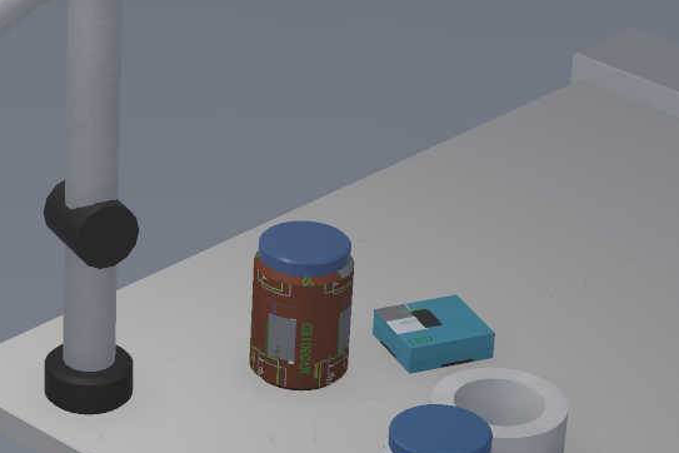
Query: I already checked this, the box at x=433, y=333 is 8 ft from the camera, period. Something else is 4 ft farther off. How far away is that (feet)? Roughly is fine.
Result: 12
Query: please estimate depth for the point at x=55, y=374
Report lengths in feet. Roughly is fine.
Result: 8
